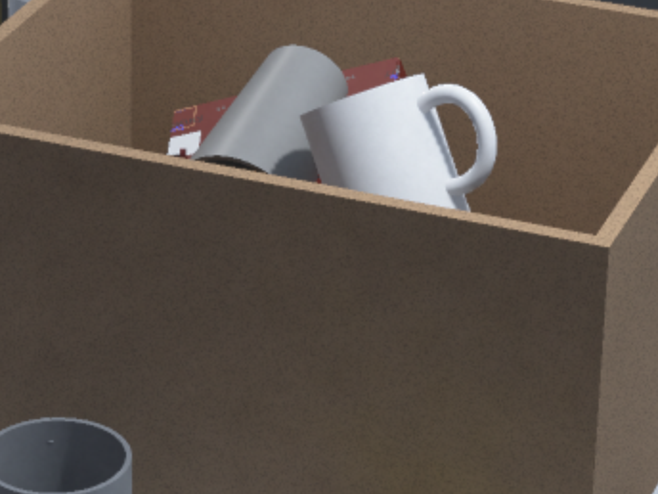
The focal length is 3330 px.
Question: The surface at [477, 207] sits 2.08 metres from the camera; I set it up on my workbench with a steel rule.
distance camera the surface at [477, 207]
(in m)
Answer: 2.08 metres

